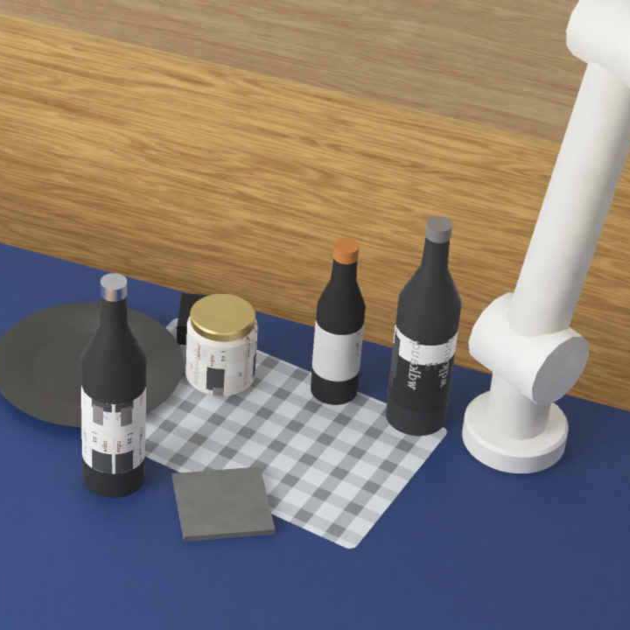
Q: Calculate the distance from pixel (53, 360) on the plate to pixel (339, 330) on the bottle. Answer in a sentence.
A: It's about 0.38 m.
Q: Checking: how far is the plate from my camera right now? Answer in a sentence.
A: It's about 2.64 m away.
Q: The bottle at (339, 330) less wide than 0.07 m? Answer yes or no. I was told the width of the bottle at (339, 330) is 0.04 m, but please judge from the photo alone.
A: yes
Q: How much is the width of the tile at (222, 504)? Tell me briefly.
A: 0.11 m, roughly.
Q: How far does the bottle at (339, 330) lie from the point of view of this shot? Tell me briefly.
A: Looks like 2.51 m.
